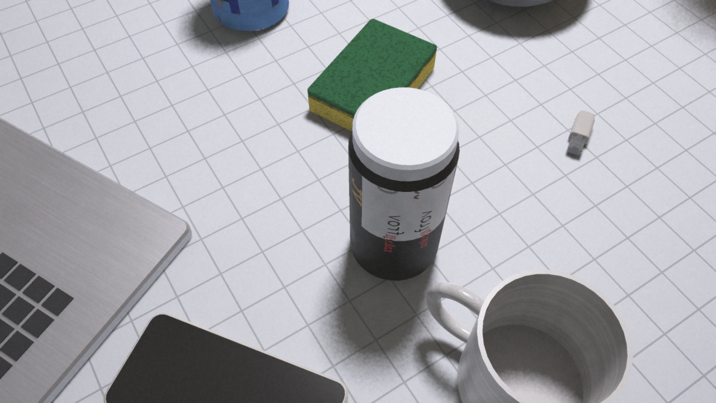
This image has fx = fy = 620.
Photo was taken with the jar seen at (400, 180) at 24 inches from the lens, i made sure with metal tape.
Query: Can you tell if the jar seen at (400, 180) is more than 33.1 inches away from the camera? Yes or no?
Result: no
